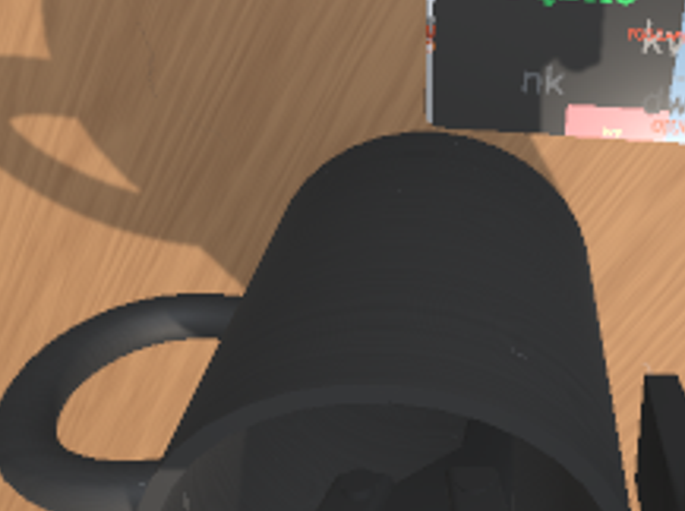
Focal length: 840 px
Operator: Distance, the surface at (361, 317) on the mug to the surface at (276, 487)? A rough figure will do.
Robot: 0.07 meters.
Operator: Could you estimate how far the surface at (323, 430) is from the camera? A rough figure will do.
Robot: 0.19 meters.
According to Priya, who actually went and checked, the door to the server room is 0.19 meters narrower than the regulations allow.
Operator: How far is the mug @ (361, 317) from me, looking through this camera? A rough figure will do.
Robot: 0.12 meters.
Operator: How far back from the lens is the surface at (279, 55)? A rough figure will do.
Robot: 0.18 meters.
